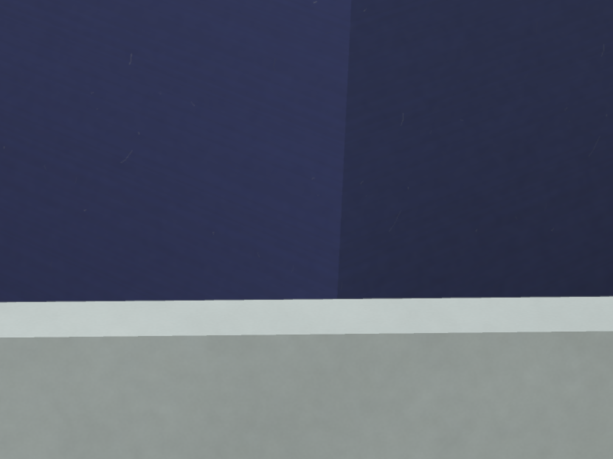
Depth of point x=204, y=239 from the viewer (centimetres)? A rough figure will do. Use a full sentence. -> Seen from the camera, point x=204, y=239 lies at a depth of 131 cm.
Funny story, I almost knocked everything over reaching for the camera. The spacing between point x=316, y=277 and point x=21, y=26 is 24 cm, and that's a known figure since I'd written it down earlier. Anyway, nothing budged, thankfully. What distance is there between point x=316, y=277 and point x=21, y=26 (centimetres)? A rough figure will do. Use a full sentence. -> The distance from point x=316, y=277 to point x=21, y=26 is 24 cm.
